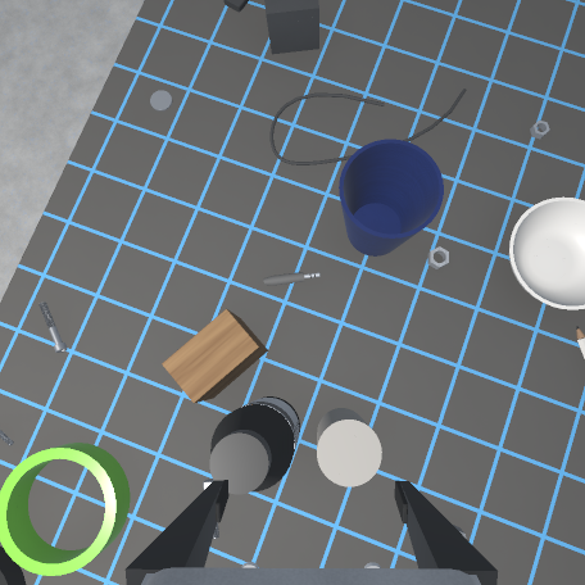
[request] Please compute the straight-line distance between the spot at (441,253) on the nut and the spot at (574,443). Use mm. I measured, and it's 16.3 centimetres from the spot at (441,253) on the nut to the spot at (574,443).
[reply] 163 millimetres
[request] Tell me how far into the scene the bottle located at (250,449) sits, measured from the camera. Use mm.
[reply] approximately 182 millimetres
